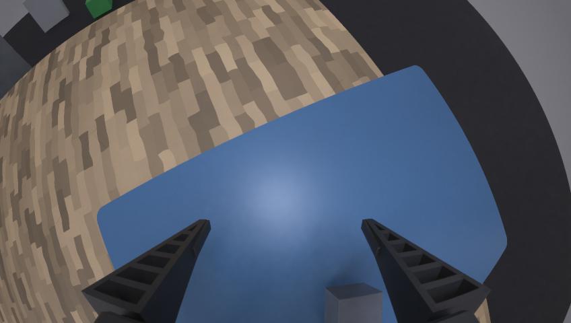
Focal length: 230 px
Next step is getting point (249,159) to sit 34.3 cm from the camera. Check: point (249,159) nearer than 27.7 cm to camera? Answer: Yes
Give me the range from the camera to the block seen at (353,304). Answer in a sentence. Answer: The camera sees the block seen at (353,304) at a depth of 14 cm.
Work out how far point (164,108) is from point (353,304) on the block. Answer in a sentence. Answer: Between point (353,304) on the block and point (164,108), the distance is 24.4 cm.
